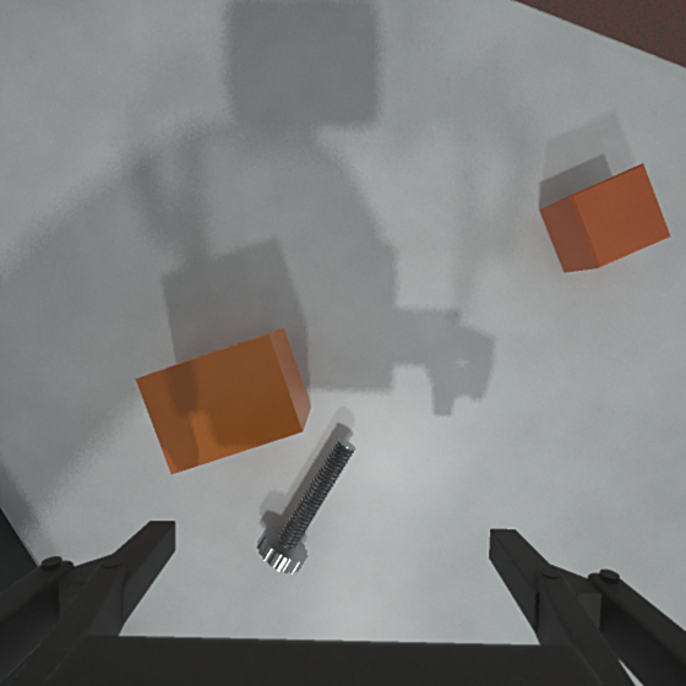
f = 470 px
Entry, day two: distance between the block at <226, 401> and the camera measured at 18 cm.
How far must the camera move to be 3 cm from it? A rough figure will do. 15 cm
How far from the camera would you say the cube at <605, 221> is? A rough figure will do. 19 cm
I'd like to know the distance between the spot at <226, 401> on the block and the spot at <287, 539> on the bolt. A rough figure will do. 8 cm
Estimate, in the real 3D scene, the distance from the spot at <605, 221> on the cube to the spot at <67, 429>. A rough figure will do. 25 cm
